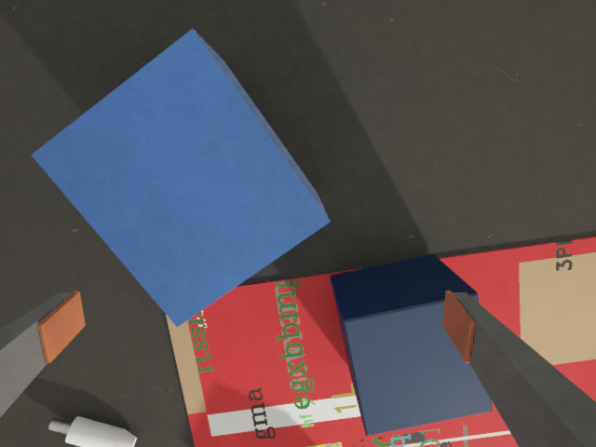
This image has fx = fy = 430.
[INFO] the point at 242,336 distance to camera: 21 centimetres
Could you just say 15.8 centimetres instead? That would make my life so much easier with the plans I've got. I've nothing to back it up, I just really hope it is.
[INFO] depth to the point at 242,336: 21 centimetres
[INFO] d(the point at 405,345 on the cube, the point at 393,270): 4.2 centimetres
